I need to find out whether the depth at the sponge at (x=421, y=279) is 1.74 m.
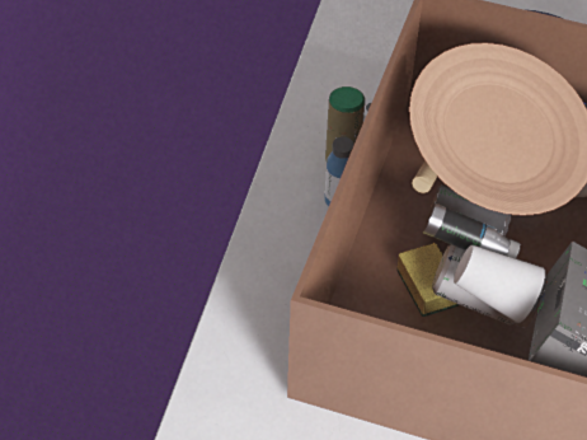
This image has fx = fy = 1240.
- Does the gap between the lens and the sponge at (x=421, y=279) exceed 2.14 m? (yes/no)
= no
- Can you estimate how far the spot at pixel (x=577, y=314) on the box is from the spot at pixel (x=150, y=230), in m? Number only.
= 1.51
